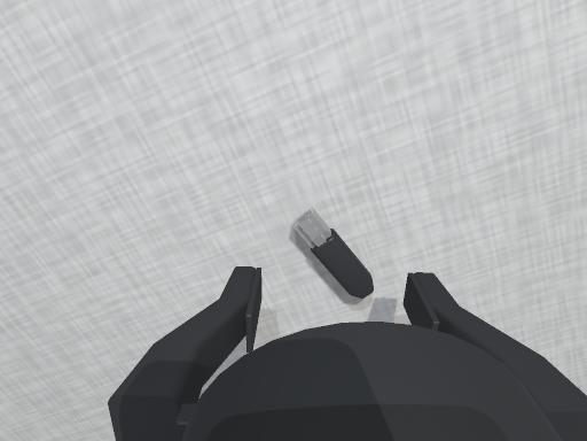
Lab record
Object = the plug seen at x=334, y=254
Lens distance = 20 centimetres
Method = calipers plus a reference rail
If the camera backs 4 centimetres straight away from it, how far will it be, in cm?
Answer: 24
